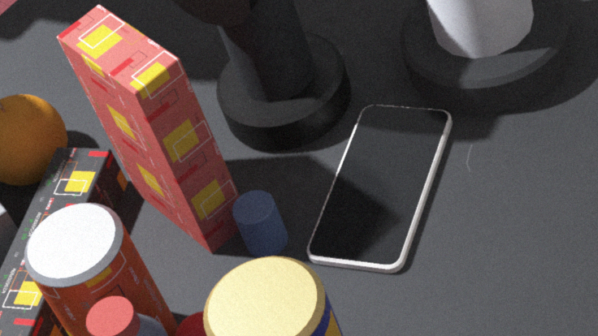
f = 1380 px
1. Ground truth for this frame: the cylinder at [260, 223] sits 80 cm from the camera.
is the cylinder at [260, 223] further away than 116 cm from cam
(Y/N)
N
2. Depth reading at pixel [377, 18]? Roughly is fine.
94 cm
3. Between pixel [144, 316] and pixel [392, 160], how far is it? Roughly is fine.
20 cm
